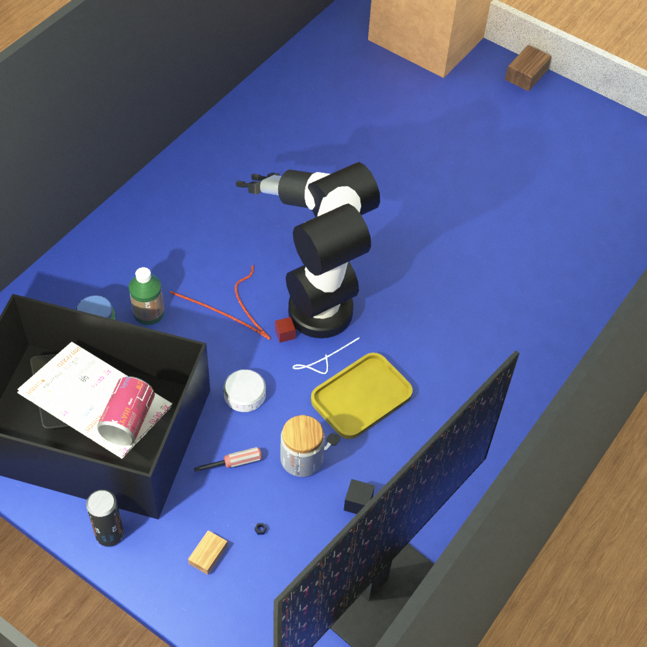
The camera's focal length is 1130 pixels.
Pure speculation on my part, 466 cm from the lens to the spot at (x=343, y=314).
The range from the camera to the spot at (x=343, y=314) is 238 cm.
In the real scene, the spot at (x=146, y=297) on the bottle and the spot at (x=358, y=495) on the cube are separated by 60 cm, point to point.
